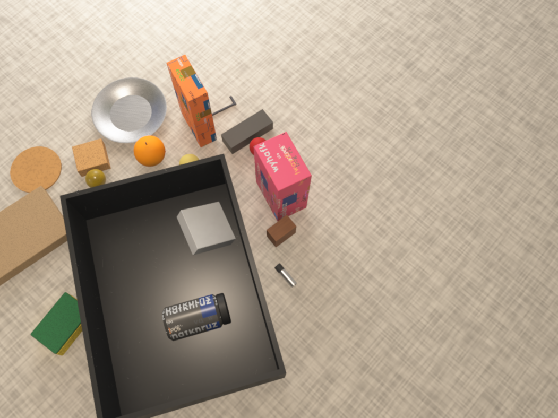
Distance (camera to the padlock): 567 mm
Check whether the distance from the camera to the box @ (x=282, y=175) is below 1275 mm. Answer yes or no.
Yes
